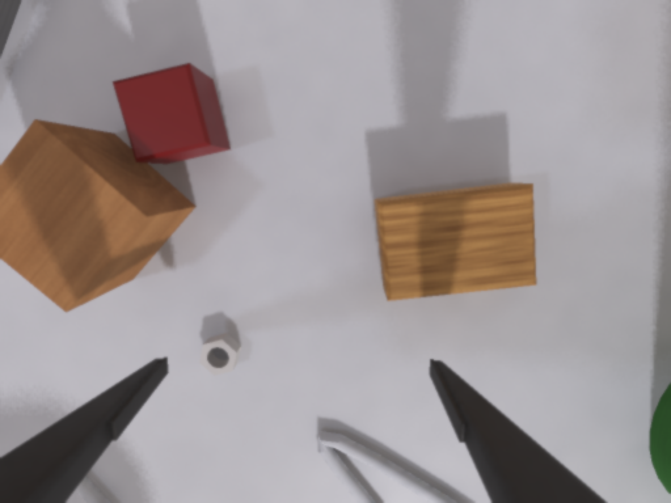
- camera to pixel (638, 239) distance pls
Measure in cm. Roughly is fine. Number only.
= 15
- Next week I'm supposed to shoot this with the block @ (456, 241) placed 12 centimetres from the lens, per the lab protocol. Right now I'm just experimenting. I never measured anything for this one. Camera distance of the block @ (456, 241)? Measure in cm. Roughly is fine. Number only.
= 13
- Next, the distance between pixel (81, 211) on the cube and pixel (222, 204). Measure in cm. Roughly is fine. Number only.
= 5
